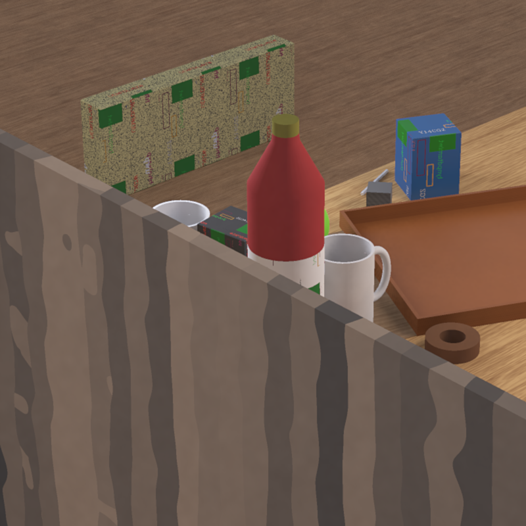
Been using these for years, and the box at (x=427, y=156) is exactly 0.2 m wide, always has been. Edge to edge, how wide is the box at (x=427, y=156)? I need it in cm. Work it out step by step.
Real size = 20.0 cm (from the question)
Answer: 20.0 cm
